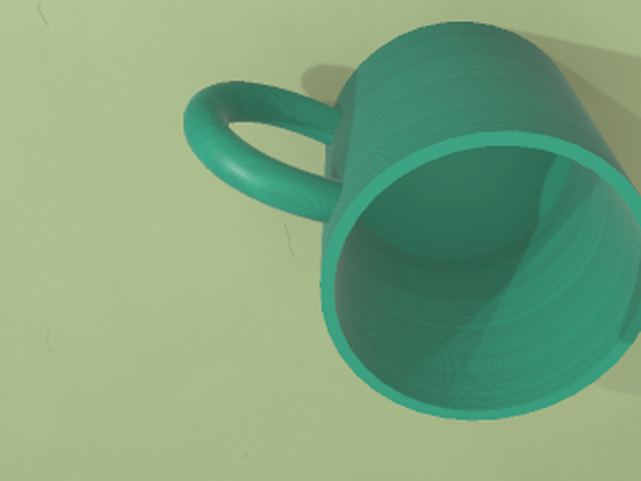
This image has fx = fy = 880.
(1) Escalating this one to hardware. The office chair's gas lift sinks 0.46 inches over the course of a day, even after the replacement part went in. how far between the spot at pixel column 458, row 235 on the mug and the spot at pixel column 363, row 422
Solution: approximately 3.3 inches
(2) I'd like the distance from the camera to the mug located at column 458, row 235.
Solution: approximately 10.5 inches
